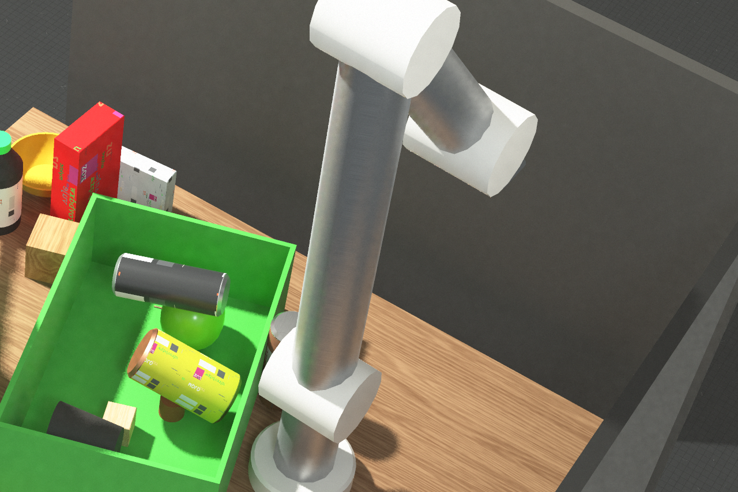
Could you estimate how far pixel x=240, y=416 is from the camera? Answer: 2.22m
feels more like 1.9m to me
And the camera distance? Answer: 2.22m
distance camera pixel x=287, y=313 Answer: 2.32m
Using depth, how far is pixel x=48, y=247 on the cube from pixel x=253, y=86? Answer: 0.35m
